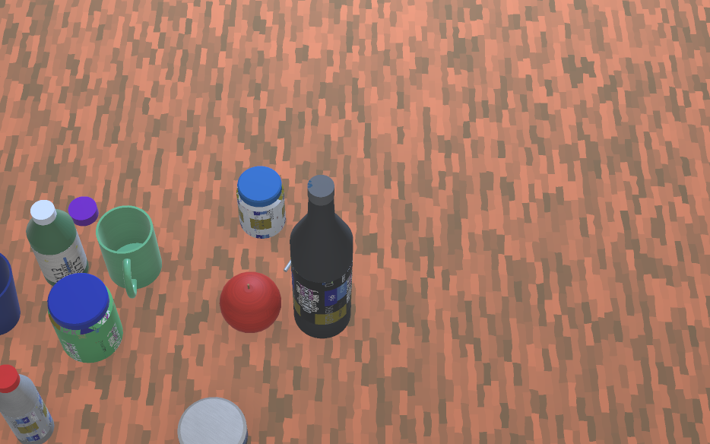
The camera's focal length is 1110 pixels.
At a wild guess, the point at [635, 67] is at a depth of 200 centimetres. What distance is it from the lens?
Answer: 172 centimetres
